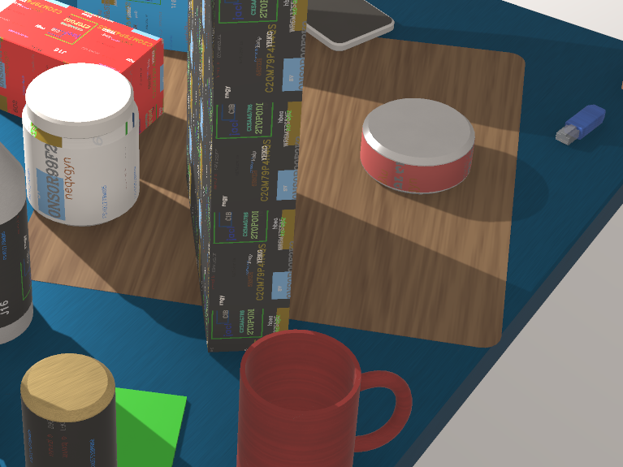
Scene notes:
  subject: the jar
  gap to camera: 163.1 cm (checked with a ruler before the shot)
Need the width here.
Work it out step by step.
Depth = 163.1 cm, as given
Opposite edges: (24, 145), (138, 144)
Size in pixels = sqrt((138 - 24)**2 + (145 - 144)**2) = 114 px
Focal length ~ 1690 px
Real size = depth * size in pixels / focal length = 163.1 * 114 / 1690 = 11.0 cm
